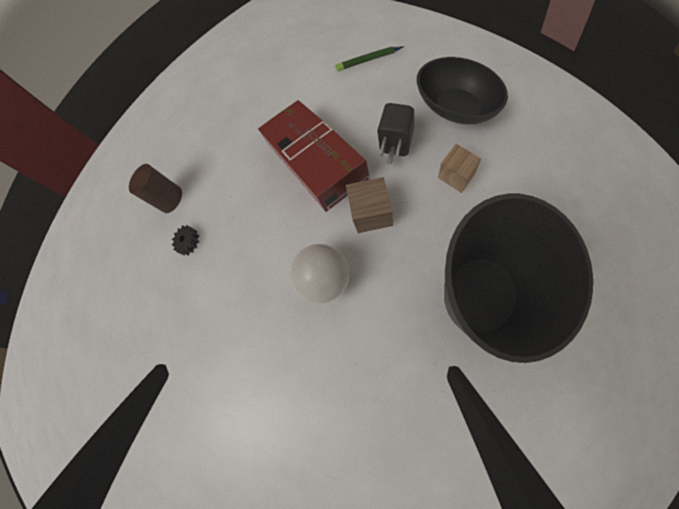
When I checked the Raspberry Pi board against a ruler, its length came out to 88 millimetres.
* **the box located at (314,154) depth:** 225 millimetres
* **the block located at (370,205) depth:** 205 millimetres
